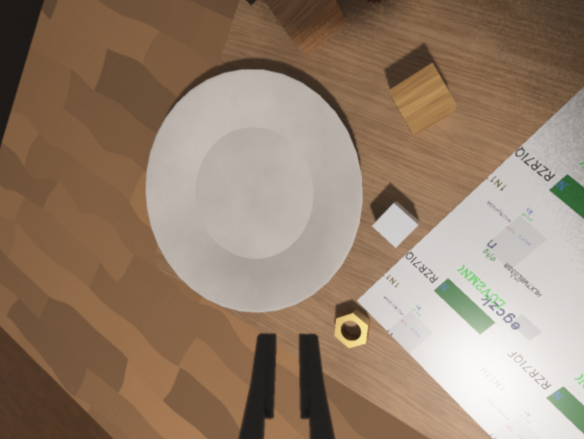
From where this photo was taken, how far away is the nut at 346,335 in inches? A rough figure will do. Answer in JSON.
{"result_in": 12}
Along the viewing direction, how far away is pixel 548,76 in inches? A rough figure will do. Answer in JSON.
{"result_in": 10}
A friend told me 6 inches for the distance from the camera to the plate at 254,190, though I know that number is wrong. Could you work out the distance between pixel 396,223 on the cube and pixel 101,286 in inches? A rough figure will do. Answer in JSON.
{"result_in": 13}
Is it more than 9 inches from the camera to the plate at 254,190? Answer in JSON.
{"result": true}
